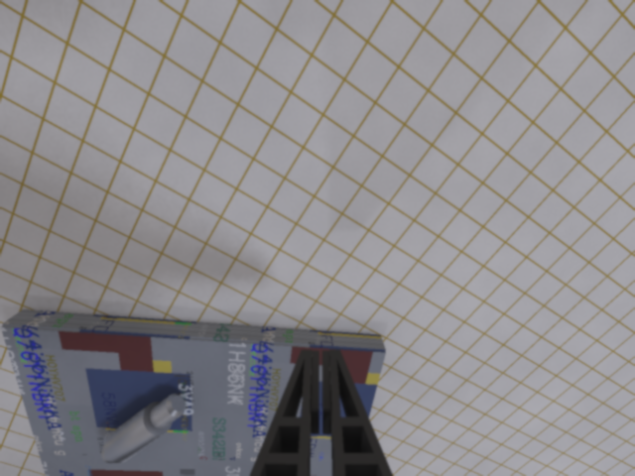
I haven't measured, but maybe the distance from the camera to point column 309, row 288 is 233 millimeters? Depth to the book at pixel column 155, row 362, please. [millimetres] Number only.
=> 145
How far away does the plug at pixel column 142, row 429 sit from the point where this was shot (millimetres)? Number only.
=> 141
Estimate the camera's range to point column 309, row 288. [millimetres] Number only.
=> 148
